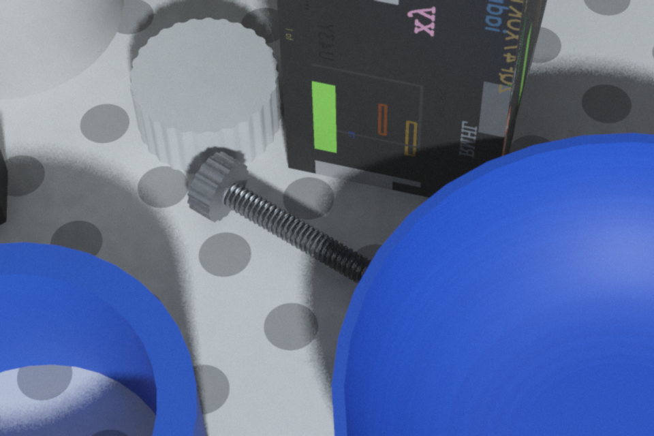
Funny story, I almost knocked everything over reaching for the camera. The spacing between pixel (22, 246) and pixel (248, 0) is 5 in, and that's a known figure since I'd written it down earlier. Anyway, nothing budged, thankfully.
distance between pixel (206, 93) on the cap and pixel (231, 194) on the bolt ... 1 in
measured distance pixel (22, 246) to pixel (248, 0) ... 5 in
